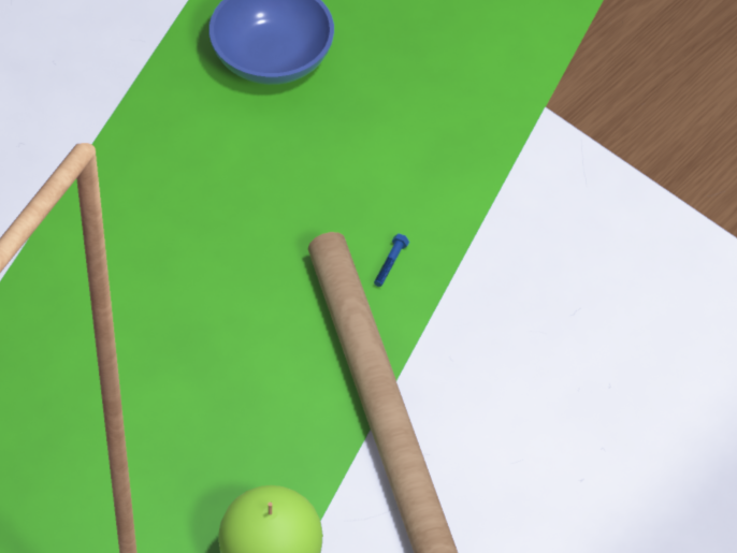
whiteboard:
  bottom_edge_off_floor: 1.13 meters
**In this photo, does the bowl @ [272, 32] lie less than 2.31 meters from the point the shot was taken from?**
yes

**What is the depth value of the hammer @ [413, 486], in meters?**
It's about 1.53 meters away.

